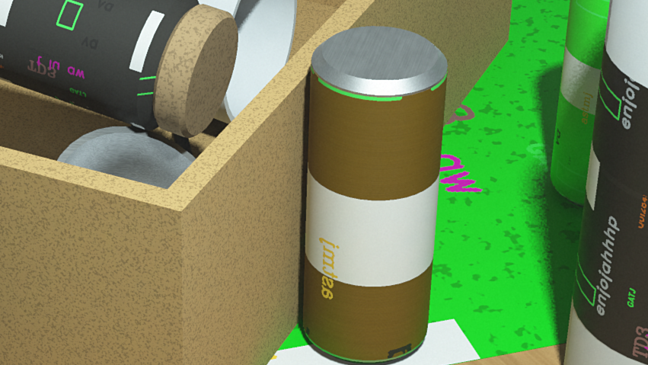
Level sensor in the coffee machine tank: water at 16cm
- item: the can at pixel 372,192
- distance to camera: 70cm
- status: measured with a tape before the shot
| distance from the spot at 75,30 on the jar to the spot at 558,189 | 24cm |
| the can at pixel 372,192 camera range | 70cm |
